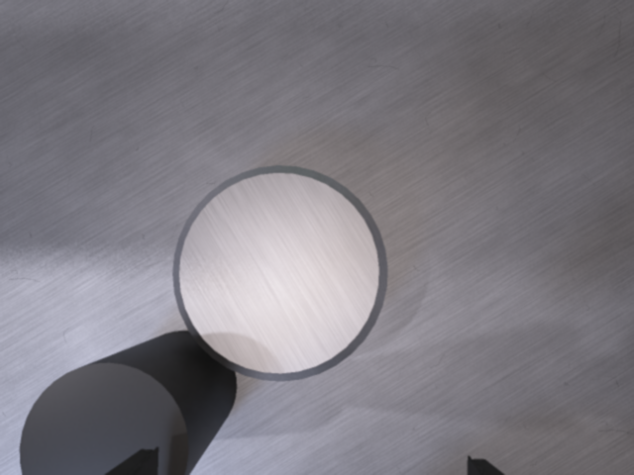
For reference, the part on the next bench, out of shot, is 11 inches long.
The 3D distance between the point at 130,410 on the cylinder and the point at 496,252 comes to 6.4 inches.
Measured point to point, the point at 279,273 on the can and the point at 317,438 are 3.3 inches apart.
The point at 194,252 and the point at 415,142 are 4.4 inches apart.
